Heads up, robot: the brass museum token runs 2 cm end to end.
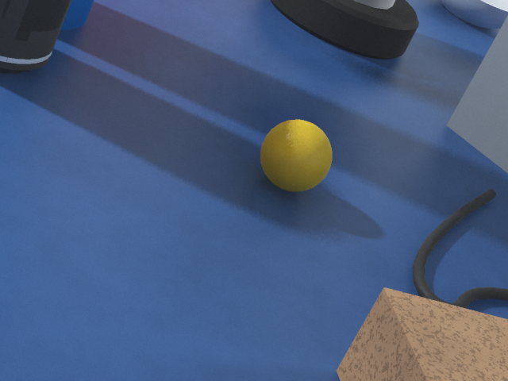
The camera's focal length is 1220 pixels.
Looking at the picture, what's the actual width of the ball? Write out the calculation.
Distance ≈ 71.3 cm
Edges: (260, 155), (332, 155)
Span in the image = 332 − 260 = 72 px
True span = distance × span in the image / focal length = 71.3 × 72 / 1220 = 4.2 cm
